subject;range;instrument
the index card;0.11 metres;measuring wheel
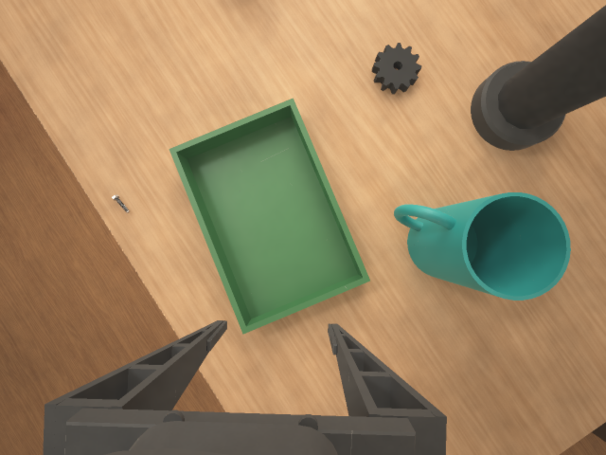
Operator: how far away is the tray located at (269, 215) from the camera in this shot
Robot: Roughly 0.284 metres
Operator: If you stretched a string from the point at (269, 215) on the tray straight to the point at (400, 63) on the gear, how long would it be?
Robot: Roughly 0.218 metres
